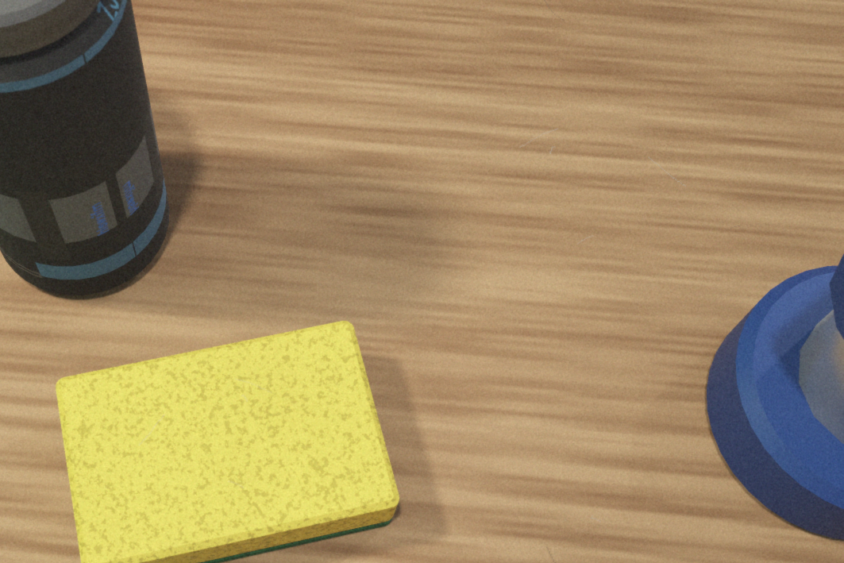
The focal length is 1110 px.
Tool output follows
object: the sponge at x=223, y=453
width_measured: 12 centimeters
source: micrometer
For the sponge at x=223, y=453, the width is 12 centimeters.
